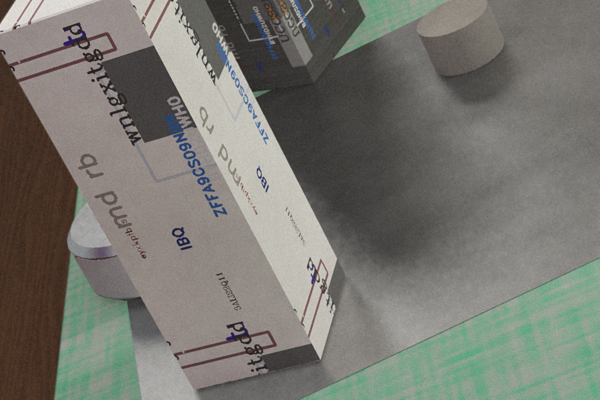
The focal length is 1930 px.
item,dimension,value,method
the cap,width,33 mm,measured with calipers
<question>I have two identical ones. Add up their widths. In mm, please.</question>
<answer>66</answer>
